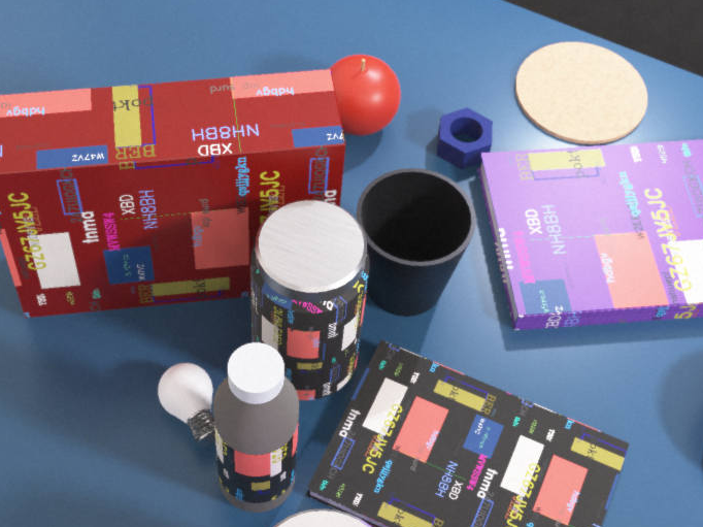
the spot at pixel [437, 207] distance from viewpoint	0.814 metres.
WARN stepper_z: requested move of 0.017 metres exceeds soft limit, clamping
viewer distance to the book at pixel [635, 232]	0.858 metres.
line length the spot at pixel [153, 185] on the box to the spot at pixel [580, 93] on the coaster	0.39 metres.
